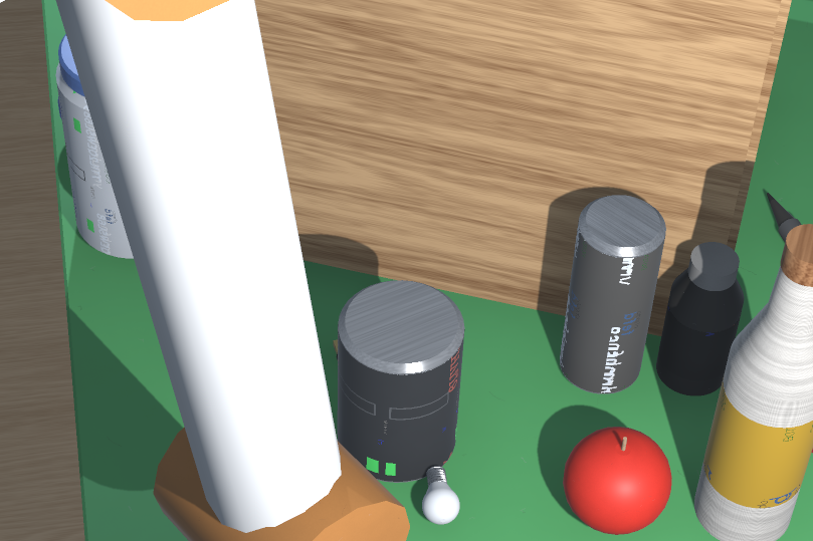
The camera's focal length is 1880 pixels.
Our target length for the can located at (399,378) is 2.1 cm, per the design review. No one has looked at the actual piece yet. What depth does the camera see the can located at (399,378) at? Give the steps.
Actual size ≈ 12.6 cm
Opposite edges: (400, 280), (400, 482)
Apparent size = 482 − 280 = 202 px
Depth = focal length × actual size ÷ apparent size = 1880 × 12.6 ÷ 202 = 117.3 cm
